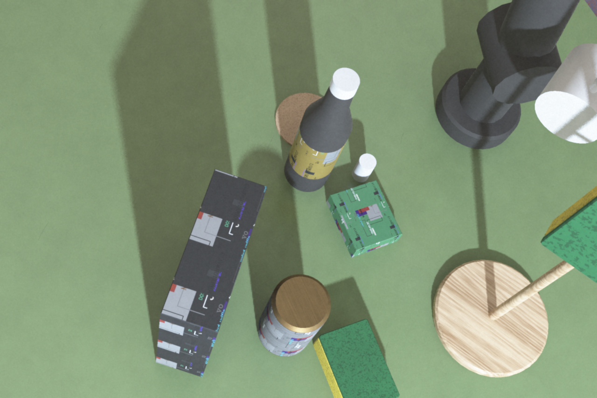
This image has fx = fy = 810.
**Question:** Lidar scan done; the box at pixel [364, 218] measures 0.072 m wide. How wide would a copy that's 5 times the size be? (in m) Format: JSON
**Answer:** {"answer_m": 0.36}

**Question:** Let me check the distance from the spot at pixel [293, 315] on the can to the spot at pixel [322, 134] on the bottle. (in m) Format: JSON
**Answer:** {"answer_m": 0.212}

